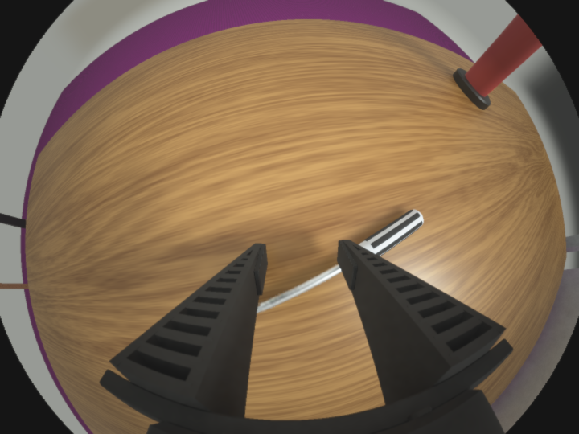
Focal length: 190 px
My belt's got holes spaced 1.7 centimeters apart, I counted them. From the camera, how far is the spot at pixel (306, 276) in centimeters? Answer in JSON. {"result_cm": 12.3}
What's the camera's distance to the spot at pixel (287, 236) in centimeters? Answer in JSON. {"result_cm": 12.7}
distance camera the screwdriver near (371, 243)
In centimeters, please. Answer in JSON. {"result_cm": 11.3}
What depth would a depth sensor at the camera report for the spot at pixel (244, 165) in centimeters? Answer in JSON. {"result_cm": 13.6}
